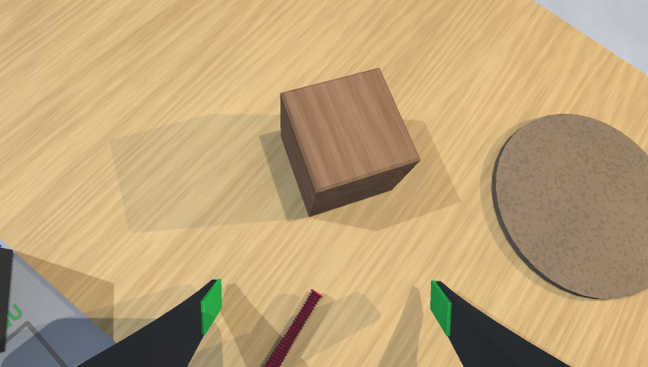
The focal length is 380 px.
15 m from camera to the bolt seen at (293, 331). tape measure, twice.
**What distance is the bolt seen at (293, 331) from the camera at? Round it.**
Roughly 15 cm. The 15 m figure must have the wrong number or unit.

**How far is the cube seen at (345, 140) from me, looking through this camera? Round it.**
14 cm

